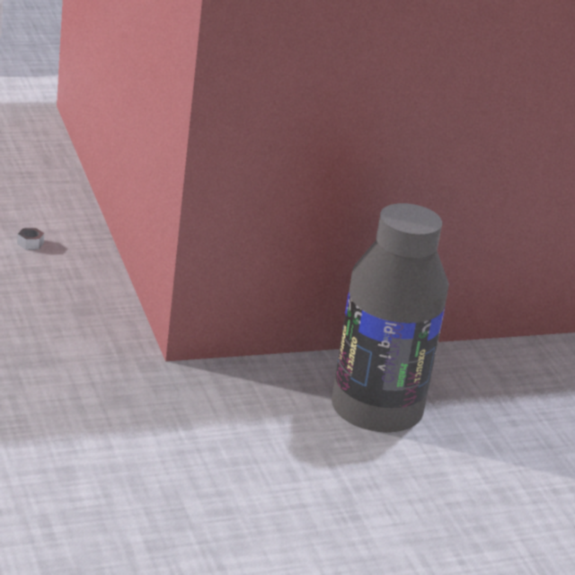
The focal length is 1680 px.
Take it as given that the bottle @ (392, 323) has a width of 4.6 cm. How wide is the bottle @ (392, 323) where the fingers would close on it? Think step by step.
Physical size ~ 4.6 cm (given)
There's nothing to calculate: the width is 4.6 cm.
